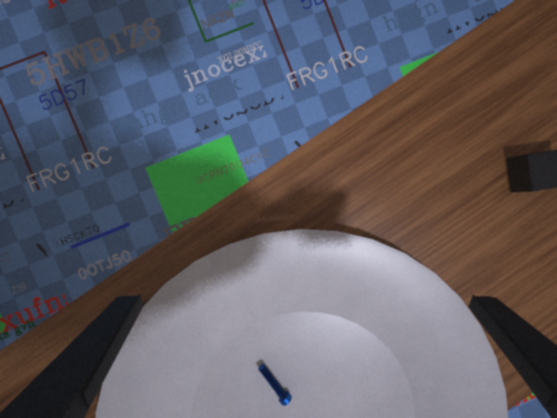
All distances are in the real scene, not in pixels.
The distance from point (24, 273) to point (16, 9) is 16 cm.
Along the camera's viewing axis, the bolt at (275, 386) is 19 cm out.
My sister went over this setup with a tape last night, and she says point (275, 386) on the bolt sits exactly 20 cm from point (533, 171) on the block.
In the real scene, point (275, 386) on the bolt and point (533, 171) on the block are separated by 20 cm, point to point.
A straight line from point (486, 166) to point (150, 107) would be 22 cm long.
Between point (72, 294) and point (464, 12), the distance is 31 cm.
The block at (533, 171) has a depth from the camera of 18 cm.
